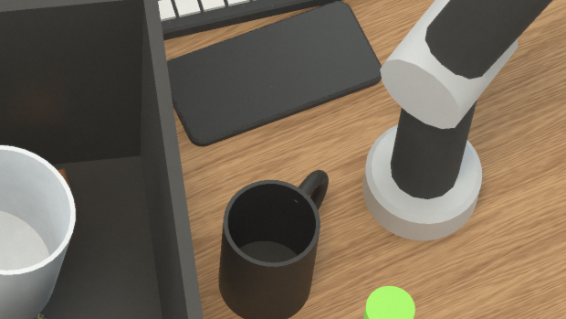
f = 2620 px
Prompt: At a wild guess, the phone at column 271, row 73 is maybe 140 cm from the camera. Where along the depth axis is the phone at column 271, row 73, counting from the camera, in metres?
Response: 1.93 metres

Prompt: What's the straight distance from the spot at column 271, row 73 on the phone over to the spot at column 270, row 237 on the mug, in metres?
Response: 0.14 metres

